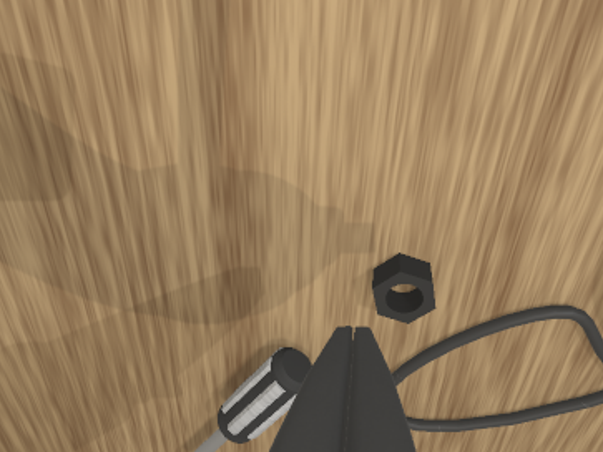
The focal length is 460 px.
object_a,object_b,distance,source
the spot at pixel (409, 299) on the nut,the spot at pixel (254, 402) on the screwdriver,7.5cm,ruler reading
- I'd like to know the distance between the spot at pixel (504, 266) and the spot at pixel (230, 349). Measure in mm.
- ~119 mm
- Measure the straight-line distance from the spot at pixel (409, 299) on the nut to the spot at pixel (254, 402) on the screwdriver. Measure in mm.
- 75 mm
